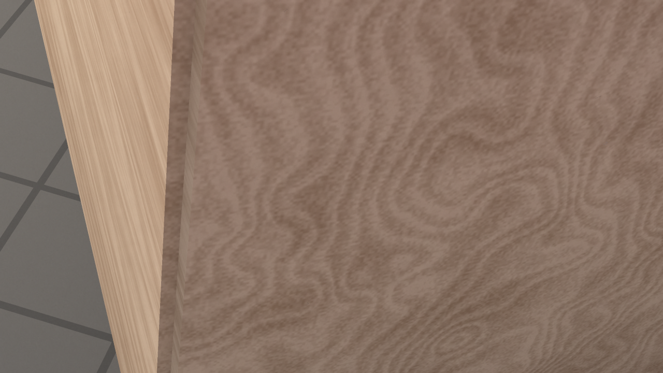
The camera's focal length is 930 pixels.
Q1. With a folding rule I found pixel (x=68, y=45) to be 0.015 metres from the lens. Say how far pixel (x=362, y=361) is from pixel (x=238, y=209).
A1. roughly 0.083 metres

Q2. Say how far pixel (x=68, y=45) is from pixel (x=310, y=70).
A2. roughly 0.179 metres

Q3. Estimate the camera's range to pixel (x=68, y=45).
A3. It looks closer to 0.316 metres, so I'd double-check that 0.015 metres.

